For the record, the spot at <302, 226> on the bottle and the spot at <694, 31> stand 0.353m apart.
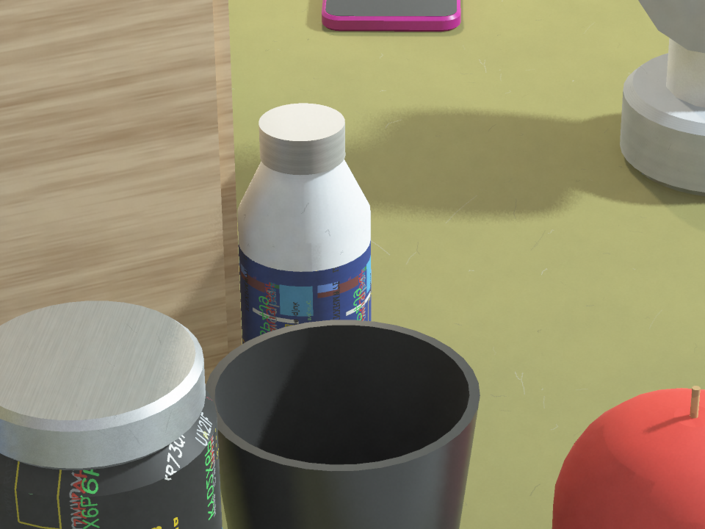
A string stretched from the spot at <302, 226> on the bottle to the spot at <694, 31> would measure 0.353m.
